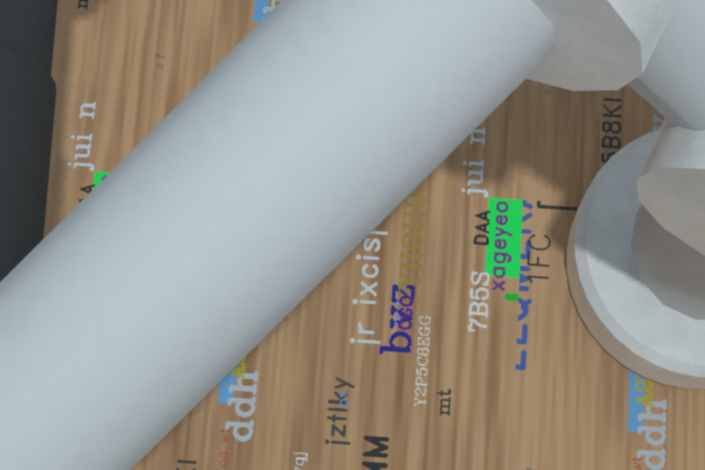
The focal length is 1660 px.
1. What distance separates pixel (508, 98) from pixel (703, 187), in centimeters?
24.3 centimeters.
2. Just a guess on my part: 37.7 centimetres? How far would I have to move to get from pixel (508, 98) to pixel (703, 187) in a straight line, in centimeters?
24.3 centimeters.
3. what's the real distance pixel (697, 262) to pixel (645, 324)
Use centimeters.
7.1 centimeters.
